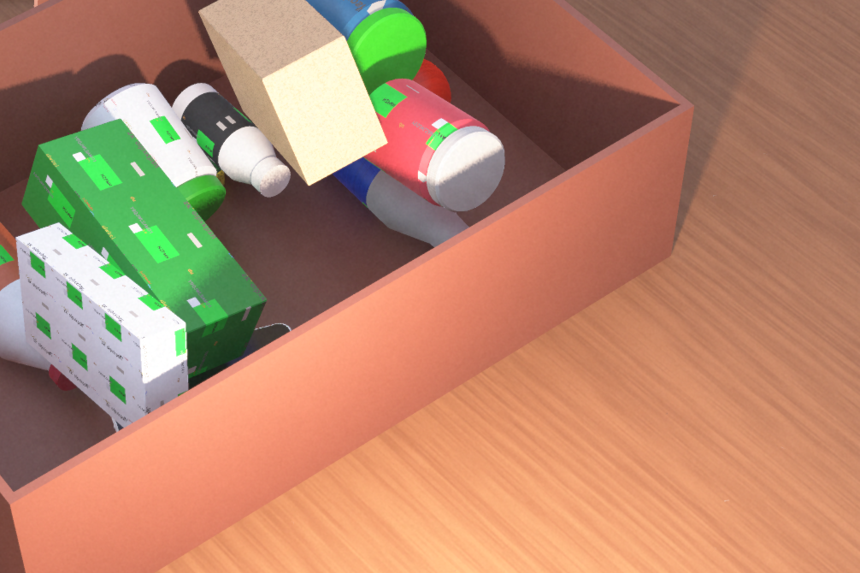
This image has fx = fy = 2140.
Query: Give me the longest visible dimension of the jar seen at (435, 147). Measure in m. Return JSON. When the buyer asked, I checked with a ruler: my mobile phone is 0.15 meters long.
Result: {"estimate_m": 0.11}
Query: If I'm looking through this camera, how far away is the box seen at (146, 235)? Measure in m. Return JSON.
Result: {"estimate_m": 1.61}
